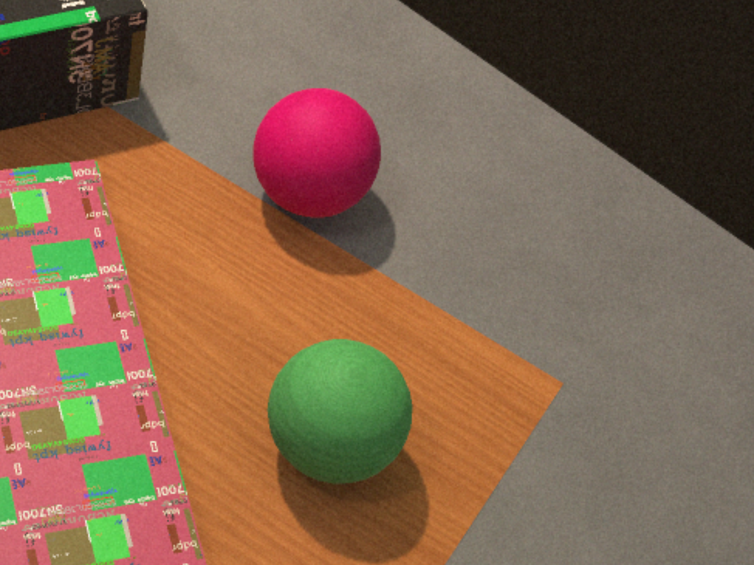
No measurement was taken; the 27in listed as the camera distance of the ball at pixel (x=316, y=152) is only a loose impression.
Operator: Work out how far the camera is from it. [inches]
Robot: 23.5
